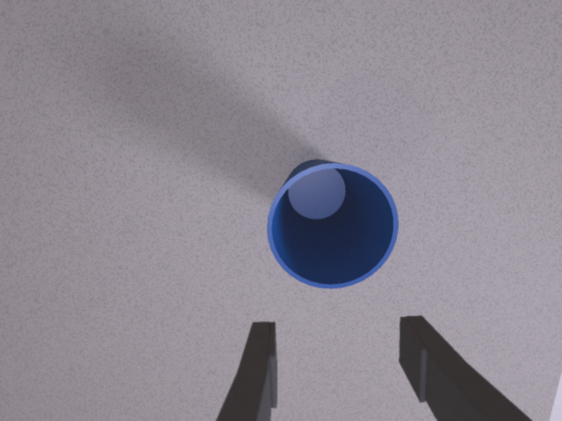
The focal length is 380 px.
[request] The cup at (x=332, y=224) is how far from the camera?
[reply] Roughly 32.2 centimetres
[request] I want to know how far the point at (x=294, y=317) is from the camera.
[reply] Roughly 37.1 centimetres
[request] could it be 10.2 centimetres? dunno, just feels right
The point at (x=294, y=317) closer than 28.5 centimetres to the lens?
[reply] No
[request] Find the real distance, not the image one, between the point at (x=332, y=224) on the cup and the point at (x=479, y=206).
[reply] Roughly 13.7 centimetres
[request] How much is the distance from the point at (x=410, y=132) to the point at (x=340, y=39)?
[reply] Roughly 9.6 centimetres
